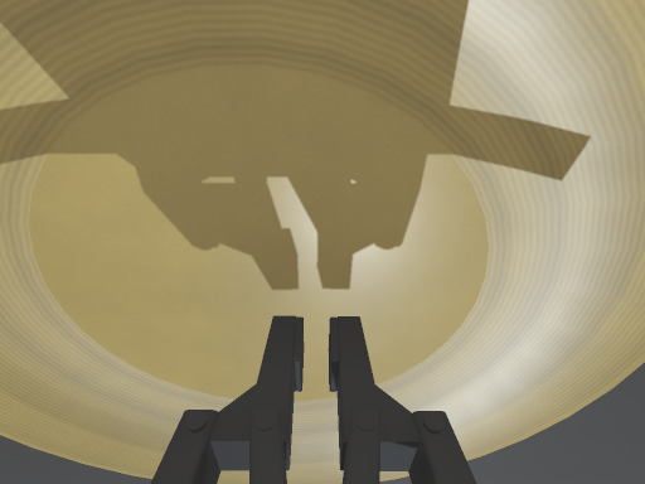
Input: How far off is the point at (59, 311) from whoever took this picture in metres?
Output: 0.132
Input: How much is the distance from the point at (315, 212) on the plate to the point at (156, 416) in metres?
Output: 0.125
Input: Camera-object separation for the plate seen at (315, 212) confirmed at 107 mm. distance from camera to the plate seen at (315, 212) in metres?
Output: 0.107
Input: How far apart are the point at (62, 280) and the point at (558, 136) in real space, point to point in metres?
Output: 0.145
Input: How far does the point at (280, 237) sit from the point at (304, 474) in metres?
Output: 0.137
